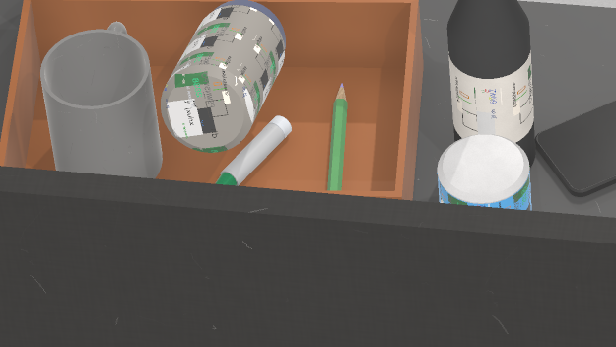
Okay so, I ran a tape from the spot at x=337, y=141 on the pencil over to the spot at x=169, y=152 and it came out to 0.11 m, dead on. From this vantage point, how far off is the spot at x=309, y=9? around 2.89 m
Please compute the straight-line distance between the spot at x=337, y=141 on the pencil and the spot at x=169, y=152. 0.11 m
